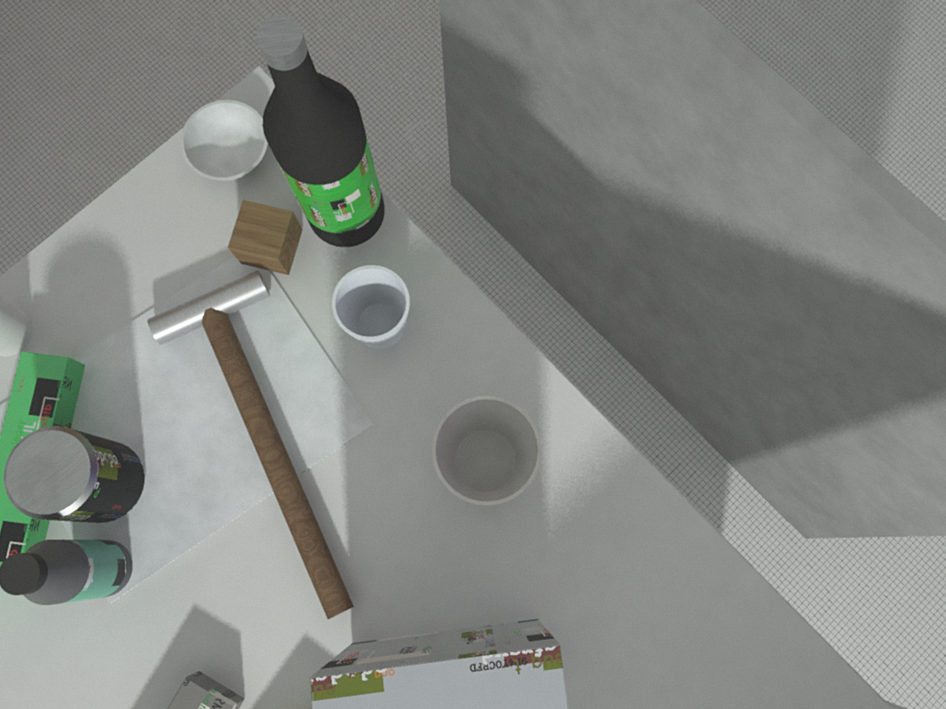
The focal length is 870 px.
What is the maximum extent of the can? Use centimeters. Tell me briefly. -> It comes to about 12 cm.
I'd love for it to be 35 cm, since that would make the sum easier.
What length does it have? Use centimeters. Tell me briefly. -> I make the can about 12 cm.
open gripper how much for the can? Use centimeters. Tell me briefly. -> It measures about 7 cm.
